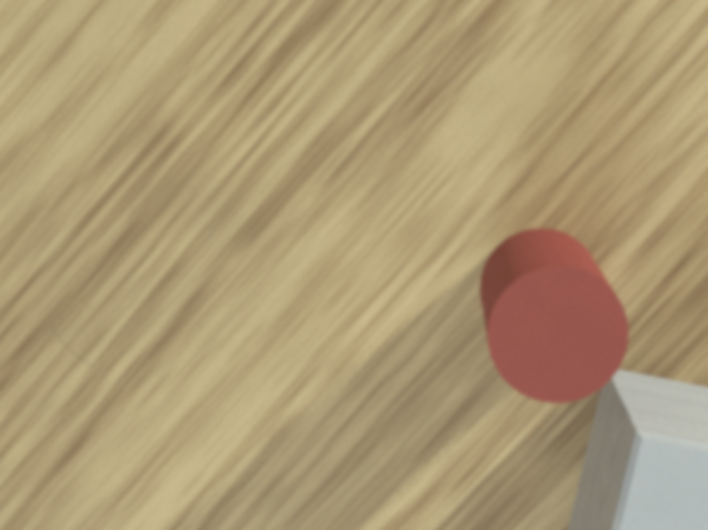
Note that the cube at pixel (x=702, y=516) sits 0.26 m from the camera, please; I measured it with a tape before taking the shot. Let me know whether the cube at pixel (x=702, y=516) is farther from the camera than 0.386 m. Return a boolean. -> false
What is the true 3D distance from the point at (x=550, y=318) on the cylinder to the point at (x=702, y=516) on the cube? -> 0.05 m
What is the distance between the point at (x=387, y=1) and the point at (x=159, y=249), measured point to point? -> 0.075 m
